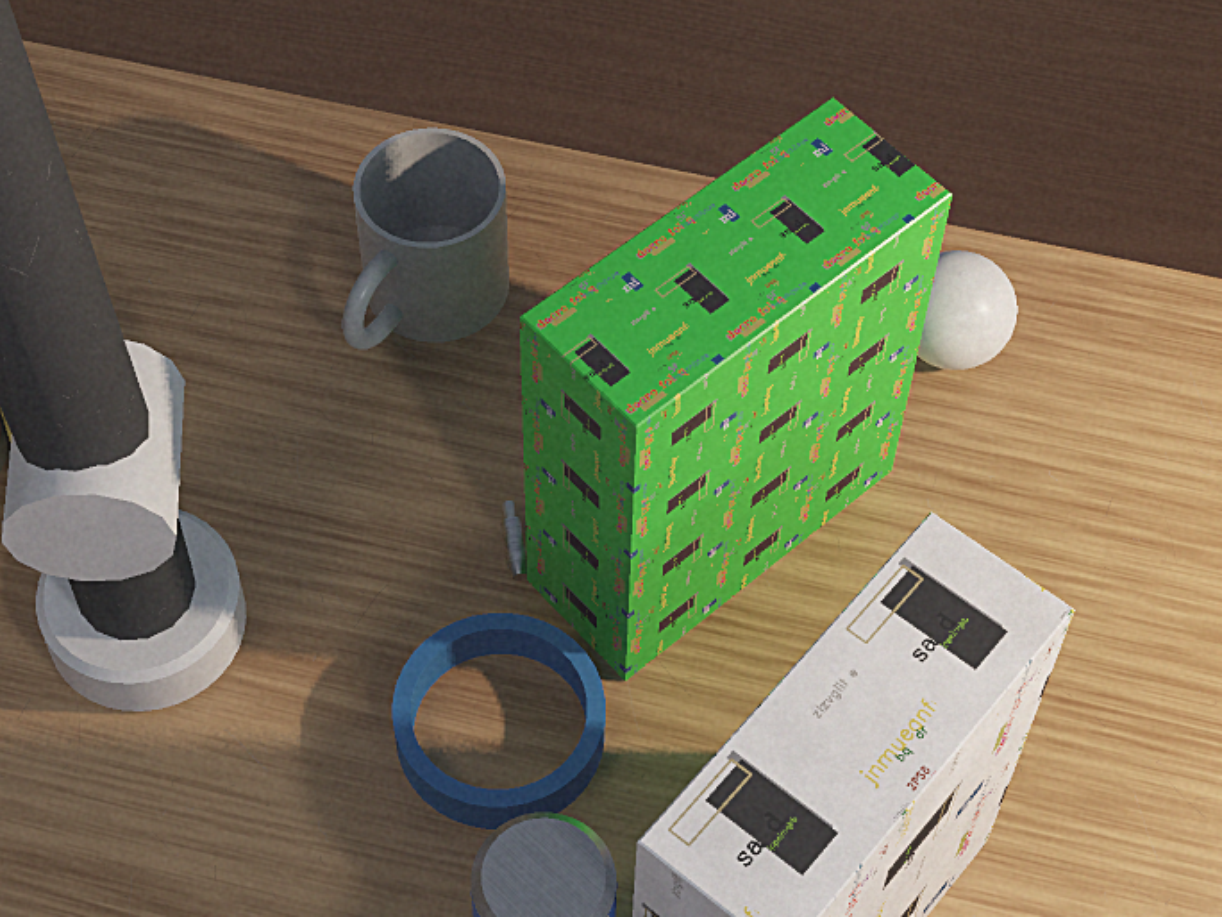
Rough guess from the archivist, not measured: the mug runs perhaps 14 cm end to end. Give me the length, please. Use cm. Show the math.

Distance from the camera ~ 111.7 cm
Edges: (426, 129), (426, 340)
Span in pixels = 340 - 129 = 211 px
Focal length ~ 2320 px
Real span = distance from the camera * span in pixels / focal length = 111.7 * 211 / 2320 = 10.2 cm
